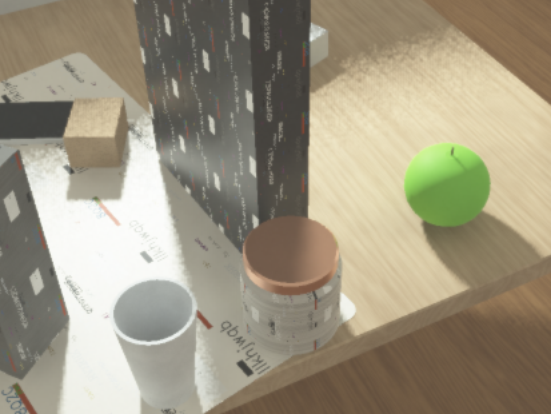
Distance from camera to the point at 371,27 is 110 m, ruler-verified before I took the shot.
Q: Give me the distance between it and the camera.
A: Roughly 110.5 centimetres. The 110 m figure must have the wrong number or unit.
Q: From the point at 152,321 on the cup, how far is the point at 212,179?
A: 16.9 centimetres
